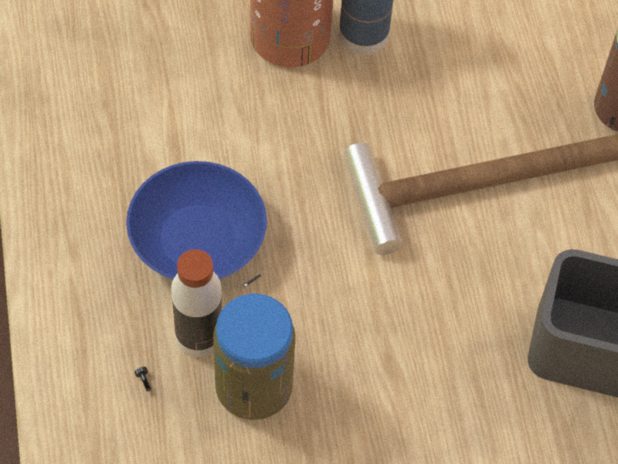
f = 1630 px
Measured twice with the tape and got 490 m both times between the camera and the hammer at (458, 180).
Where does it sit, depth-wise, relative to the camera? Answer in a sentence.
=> Roughly 1.55 m. The 490 m figure must have the wrong number or unit.
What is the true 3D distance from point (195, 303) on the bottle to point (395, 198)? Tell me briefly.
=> Just about 0.25 m.
